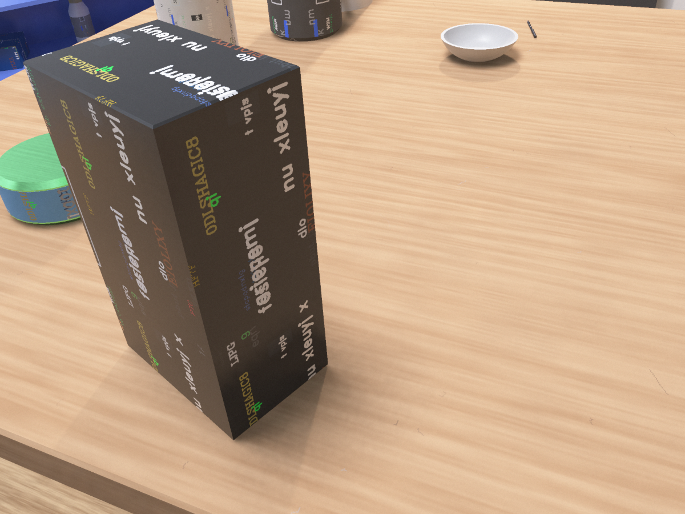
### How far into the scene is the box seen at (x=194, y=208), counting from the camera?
about 21.8 centimeters

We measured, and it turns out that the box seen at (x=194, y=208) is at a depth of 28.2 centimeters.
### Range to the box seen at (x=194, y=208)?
28.2 centimeters

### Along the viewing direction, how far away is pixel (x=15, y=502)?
about 155.8 centimeters

